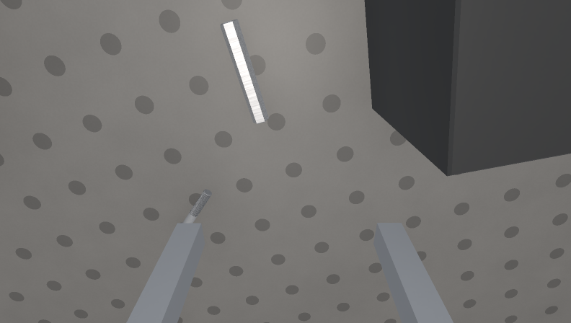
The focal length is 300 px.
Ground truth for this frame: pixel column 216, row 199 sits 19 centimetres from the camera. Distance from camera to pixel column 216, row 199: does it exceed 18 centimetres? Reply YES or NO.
YES

